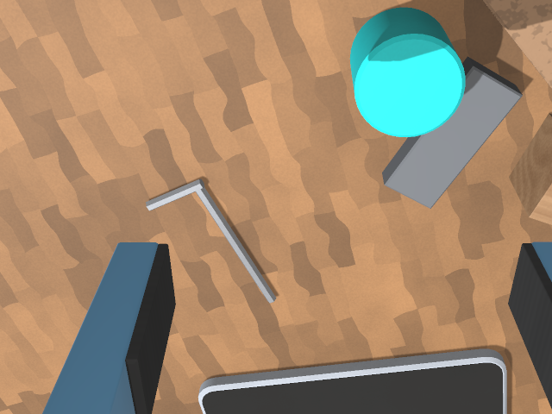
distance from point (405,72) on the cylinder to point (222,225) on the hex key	3.9 inches
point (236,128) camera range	9.5 inches
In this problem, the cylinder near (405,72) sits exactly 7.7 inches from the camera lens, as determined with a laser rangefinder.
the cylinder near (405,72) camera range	7.7 inches
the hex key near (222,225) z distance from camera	10.2 inches
